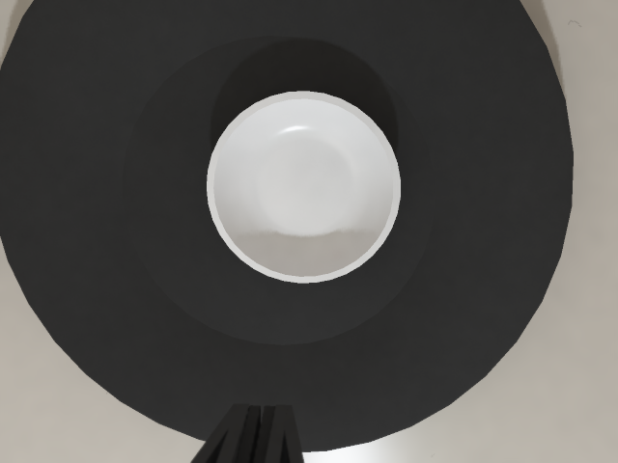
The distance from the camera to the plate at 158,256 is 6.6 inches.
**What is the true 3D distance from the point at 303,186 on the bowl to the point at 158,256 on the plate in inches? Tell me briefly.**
It comes to 2.4 inches.

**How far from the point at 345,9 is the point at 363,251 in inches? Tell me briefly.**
It comes to 3 inches.

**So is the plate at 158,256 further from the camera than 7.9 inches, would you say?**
No.

